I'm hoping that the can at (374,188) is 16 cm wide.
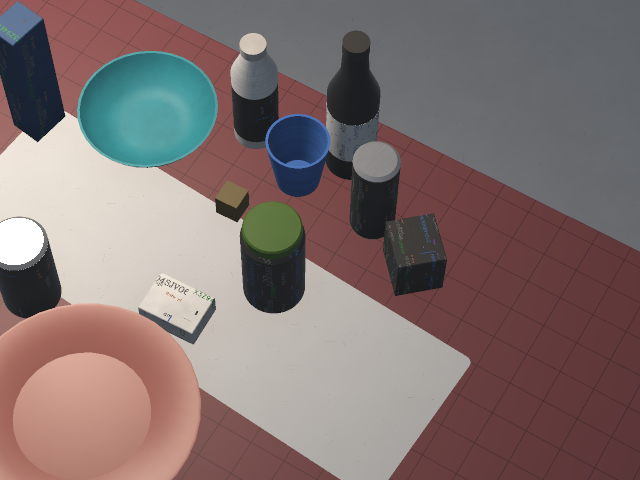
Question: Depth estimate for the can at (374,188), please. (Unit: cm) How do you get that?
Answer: Real size ≈ 5.1 cm
Opposite edges: (351, 188), (397, 192)
Size in pixels = √((397 − 351)² + (192 − 188)²) = 46 px
Focal length ≈ 1600 px
Depth = focal length × real size ÷ size in pixels = 1600 × 5.1 ÷ 46 = 177.4 cm
